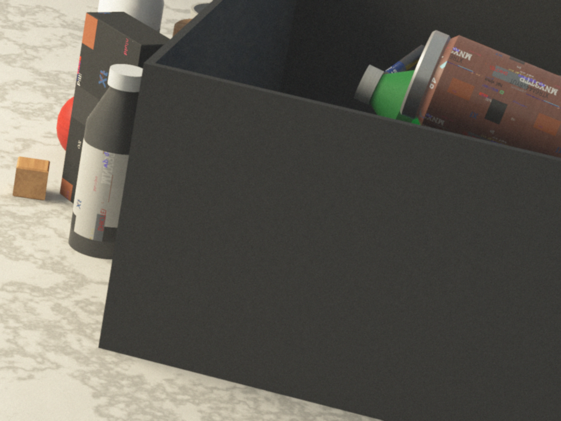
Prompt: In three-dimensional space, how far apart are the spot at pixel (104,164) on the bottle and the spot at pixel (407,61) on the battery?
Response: 0.29m or so.

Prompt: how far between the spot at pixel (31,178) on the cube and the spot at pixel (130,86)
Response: Roughly 0.17m in a straight line.

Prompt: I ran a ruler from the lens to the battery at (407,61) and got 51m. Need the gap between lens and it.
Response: That 51m doesn't fit this picture. I'd estimate 1.68m.

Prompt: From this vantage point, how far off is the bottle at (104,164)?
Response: Maybe 1.56m.

